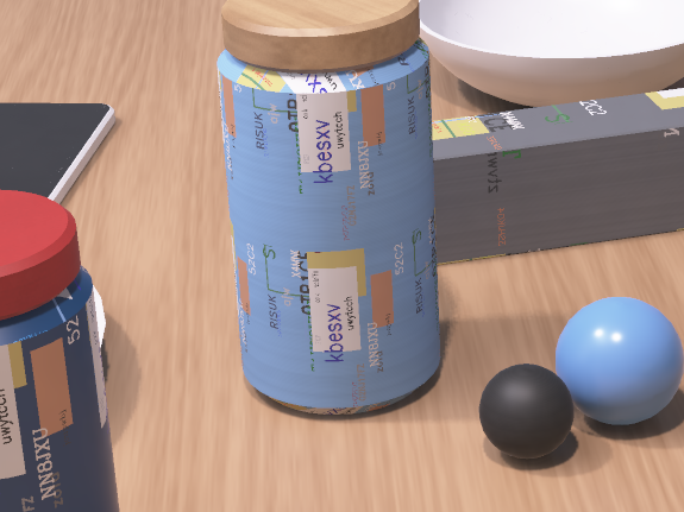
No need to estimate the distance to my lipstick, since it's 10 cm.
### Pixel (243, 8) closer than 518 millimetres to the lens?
No

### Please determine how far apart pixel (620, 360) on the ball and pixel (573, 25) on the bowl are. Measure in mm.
396 millimetres

